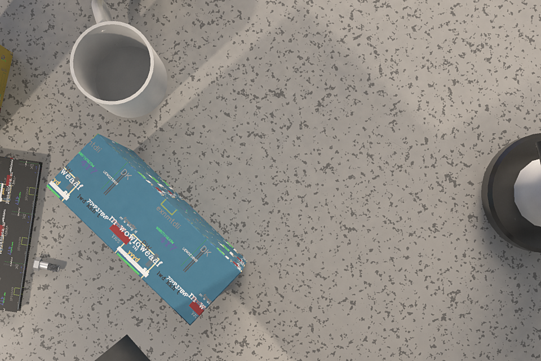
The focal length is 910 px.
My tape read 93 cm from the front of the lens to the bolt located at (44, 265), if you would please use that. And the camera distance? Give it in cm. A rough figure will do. According to the information above, 93 cm.
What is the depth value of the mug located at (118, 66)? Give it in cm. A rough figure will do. 94 cm.
